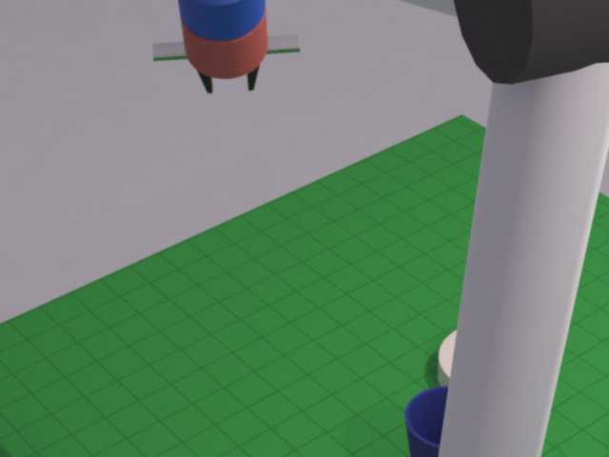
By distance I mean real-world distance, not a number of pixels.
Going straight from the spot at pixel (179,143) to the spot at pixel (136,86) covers 30.4 cm.
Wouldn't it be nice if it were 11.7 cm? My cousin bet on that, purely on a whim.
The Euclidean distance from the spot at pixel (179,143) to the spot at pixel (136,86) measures 30.4 cm.
